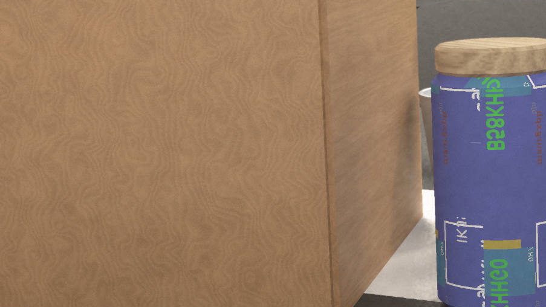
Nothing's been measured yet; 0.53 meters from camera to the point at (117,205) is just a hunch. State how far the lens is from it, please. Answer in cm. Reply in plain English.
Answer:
Somewhere near 72.4 cm.
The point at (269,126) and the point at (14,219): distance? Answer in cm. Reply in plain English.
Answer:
Around 16.3 cm.
